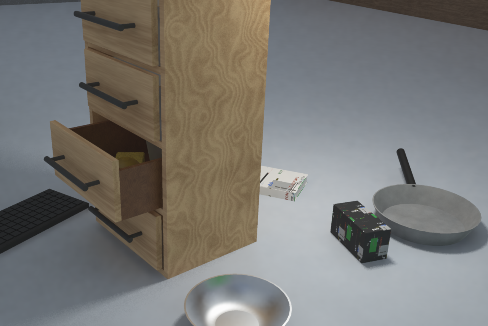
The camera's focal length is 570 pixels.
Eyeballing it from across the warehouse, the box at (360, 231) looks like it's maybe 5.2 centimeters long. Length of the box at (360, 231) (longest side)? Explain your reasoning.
Depth ≈ 119.7 cm
Endpoints: (332, 209), (386, 255)
Size in pixels = √((386 - 332)² + (255 - 209)²) = 71 px
True size = depth · size in pixels / focal length = 119.7 · 71 / 570 = 14.9 cm
